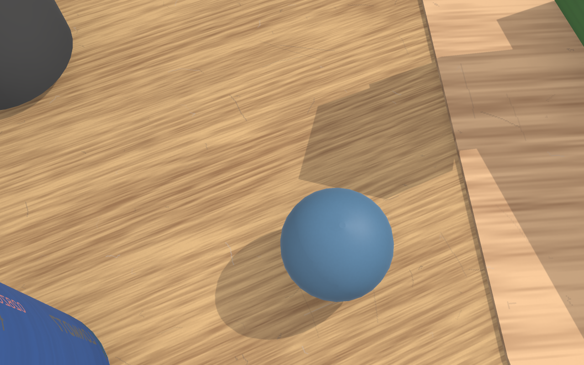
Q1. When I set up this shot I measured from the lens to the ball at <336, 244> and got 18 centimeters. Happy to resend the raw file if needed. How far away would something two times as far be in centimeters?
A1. 36

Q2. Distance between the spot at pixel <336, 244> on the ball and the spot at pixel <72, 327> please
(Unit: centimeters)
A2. 9.6

